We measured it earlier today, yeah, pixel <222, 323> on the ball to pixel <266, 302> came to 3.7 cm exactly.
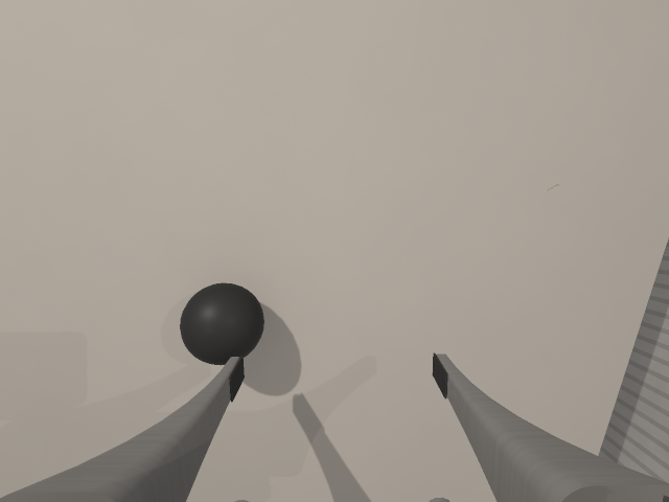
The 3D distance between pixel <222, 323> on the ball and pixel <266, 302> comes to 3.7 cm.
